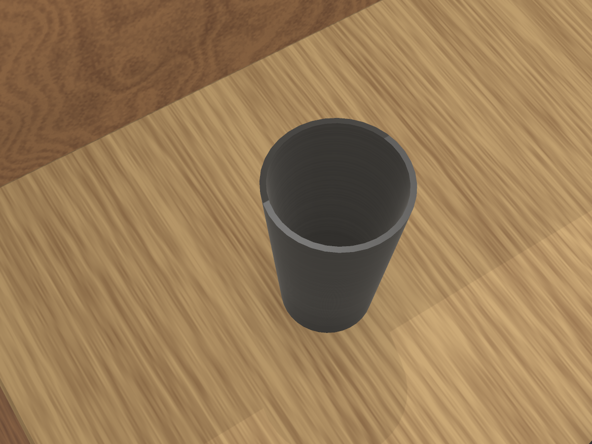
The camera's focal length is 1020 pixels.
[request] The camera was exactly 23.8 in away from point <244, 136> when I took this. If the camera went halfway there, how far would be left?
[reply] Going by the figure you gave, it's 11.9 in.
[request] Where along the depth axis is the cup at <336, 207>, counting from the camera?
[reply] The depth is 20.8 in.
